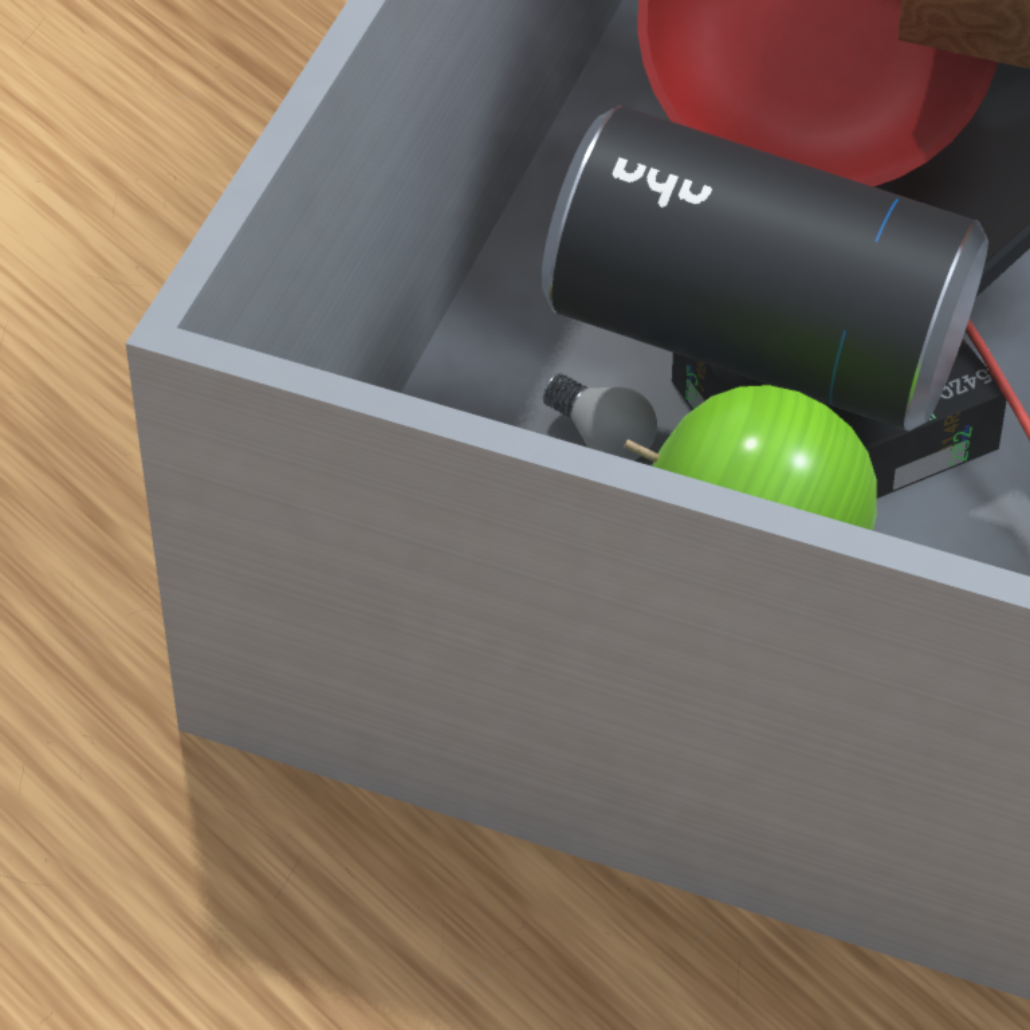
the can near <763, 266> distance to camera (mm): 964
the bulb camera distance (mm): 1052
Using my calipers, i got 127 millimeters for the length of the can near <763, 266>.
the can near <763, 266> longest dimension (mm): 127
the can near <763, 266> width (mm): 64
